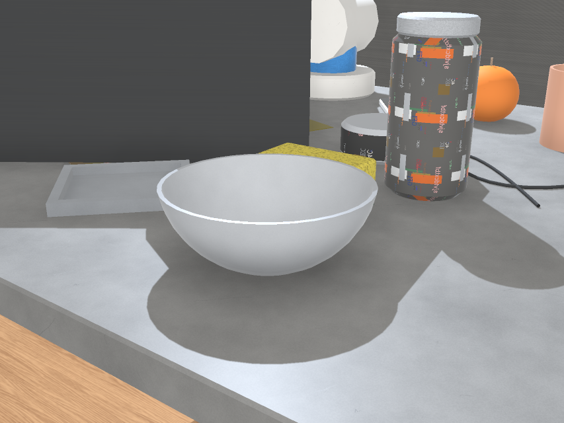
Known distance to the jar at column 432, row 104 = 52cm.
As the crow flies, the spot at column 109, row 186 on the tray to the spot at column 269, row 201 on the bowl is 16.3cm.
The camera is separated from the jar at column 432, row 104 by 52cm.
